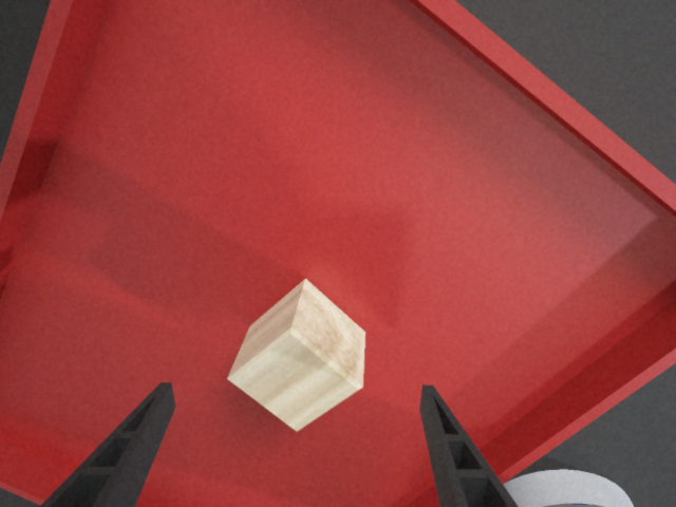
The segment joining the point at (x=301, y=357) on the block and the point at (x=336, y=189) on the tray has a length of 0.052 m.
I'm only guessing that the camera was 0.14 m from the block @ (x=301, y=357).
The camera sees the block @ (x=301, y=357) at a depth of 0.128 m.
